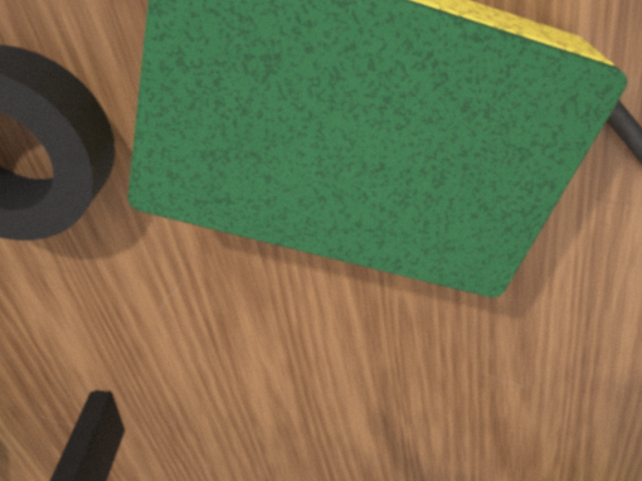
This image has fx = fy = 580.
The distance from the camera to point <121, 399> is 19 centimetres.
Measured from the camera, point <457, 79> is 10.1 centimetres away.
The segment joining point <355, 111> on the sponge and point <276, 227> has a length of 3 centimetres.
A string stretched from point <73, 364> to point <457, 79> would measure 14.5 centimetres.
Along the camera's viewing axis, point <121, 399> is 19 centimetres out.
